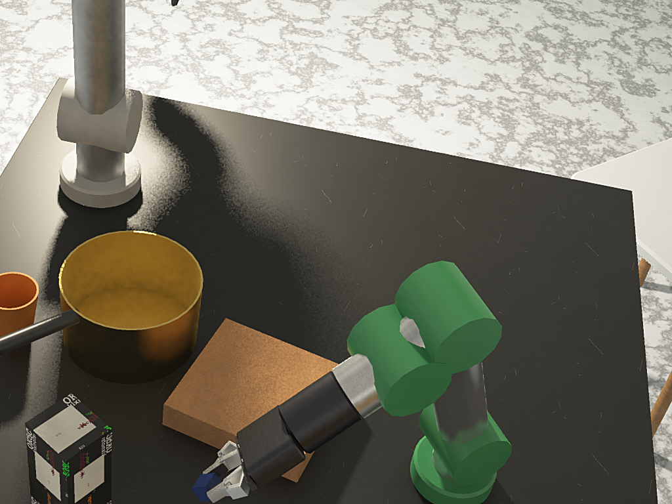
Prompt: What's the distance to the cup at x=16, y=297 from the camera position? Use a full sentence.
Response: The cup at x=16, y=297 has a depth from the camera of 1.65 m.

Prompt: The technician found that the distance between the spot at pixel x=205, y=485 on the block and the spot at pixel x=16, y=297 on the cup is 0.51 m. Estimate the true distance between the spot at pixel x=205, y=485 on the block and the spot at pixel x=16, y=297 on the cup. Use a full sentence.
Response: The spot at pixel x=205, y=485 on the block and the spot at pixel x=16, y=297 on the cup are 0.51 m apart.

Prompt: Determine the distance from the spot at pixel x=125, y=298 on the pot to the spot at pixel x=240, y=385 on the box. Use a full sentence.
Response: Measured in 3D, the distance from the spot at pixel x=125, y=298 on the pot to the spot at pixel x=240, y=385 on the box is 0.26 m.

